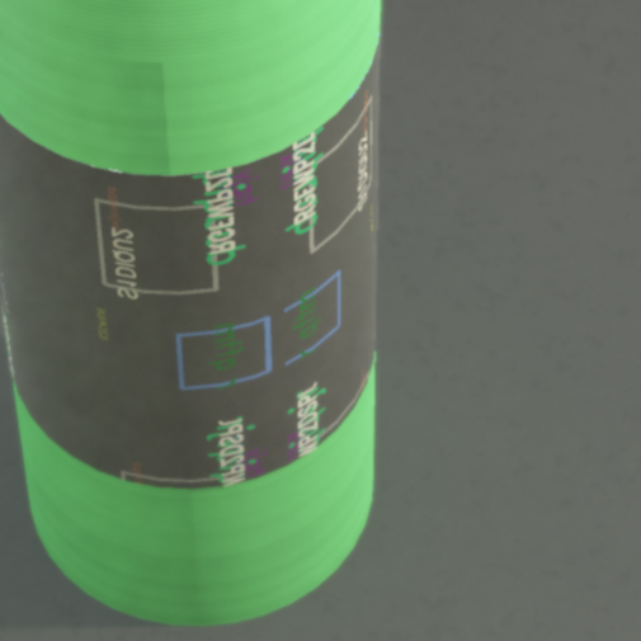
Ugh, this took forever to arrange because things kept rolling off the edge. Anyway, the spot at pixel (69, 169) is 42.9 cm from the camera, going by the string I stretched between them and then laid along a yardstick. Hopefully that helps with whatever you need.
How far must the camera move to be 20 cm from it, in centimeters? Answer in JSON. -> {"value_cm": 22.9}
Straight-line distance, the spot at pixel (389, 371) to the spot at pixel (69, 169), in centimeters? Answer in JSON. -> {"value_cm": 13.8}
